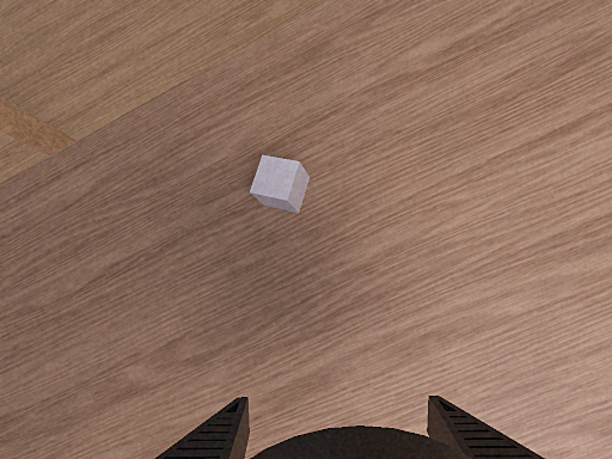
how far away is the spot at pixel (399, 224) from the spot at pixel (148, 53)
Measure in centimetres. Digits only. 180.8
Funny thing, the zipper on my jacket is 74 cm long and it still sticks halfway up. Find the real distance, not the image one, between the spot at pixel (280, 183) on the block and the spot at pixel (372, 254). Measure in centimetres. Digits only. 8.8
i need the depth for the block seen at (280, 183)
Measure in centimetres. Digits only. 28.1
